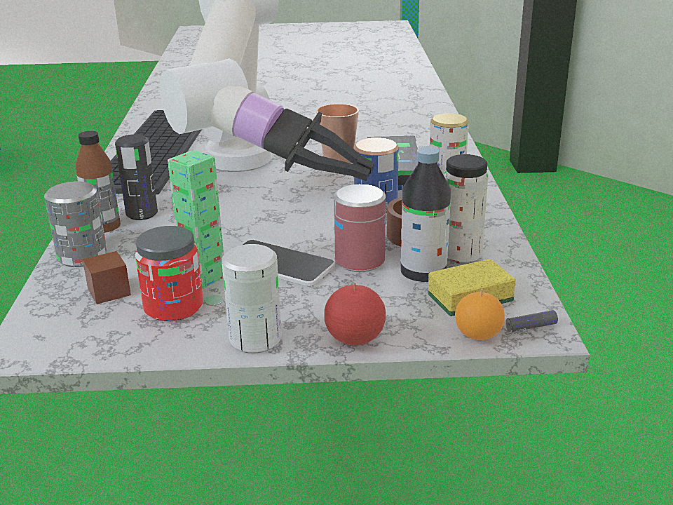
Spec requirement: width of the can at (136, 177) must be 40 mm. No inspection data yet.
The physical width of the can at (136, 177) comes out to 51 mm.
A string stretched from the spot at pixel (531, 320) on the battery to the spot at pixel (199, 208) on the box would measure 461 mm.
